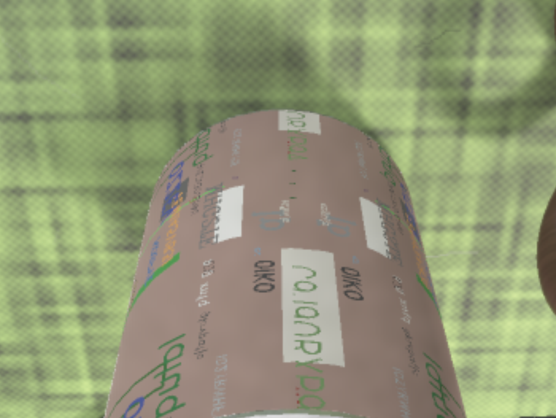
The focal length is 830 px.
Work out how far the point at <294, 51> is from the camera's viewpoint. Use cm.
21.1
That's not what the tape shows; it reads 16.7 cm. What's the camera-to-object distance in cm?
16.7
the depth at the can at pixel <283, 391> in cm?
10.7
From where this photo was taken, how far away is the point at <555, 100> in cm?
17.4
